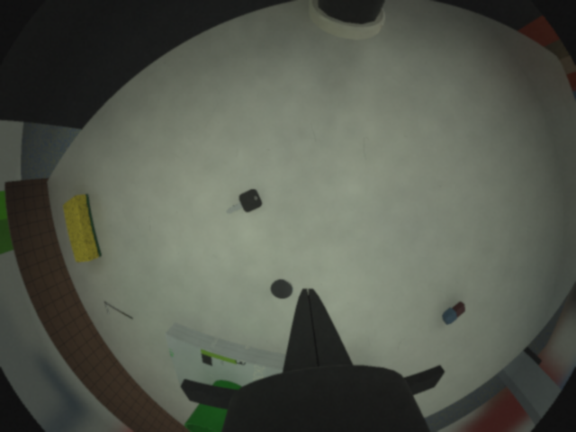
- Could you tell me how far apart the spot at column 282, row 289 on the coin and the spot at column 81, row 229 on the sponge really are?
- That's roughly 320 millimeters.
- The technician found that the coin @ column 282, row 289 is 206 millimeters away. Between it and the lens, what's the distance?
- 206 millimeters, as you mentioned.
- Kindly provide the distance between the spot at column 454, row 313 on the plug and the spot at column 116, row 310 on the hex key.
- Straight line: 537 millimeters.
